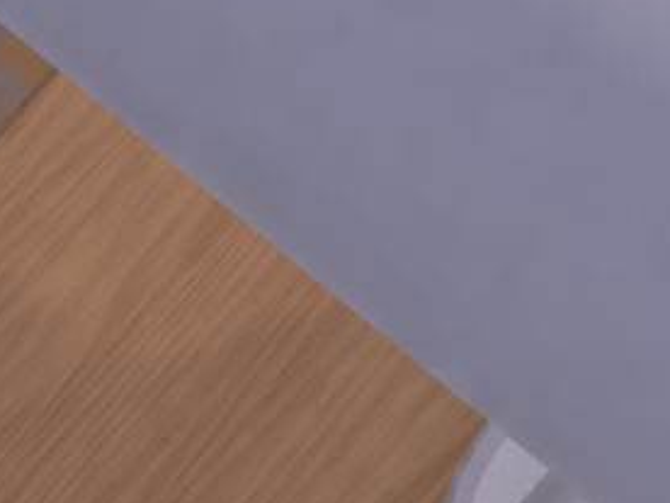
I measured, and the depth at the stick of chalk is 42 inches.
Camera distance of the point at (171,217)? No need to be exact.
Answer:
34 inches
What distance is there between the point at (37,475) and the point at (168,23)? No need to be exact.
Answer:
23 inches
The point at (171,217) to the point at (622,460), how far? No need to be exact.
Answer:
23 inches
